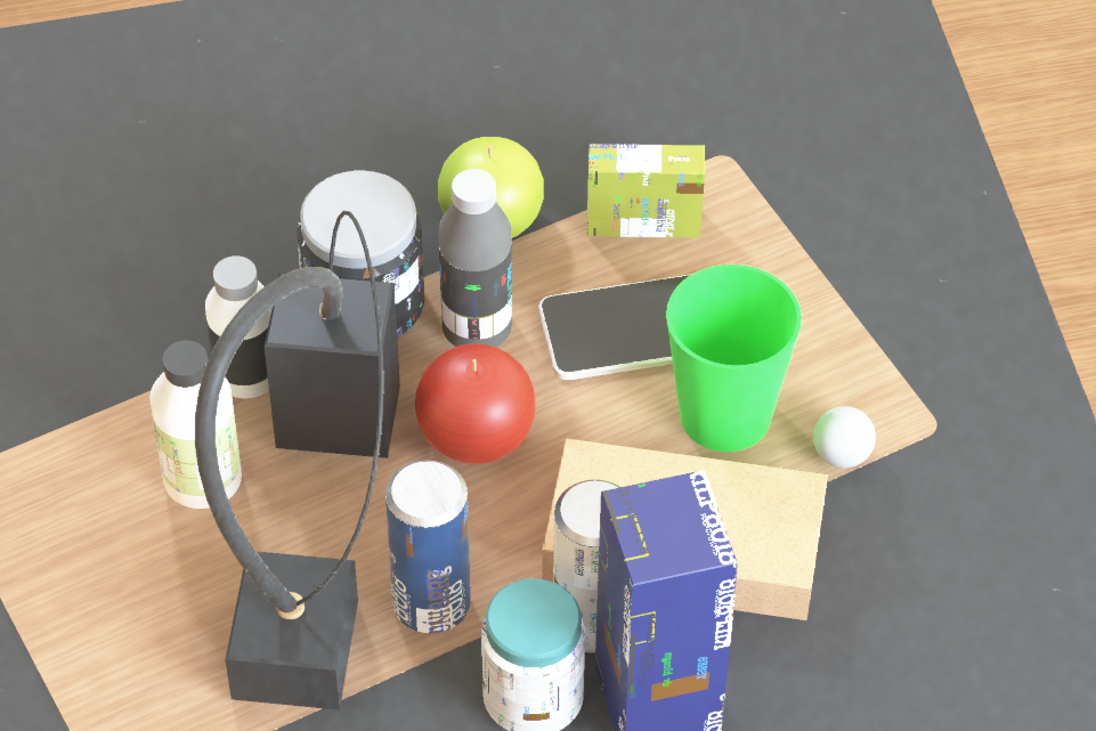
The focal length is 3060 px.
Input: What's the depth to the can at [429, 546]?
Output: 1.98 meters
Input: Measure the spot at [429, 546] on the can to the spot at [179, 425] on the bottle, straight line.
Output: 0.2 meters
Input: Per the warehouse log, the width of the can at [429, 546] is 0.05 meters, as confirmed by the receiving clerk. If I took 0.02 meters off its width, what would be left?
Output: 0.03 meters
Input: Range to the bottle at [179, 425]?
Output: 2 meters
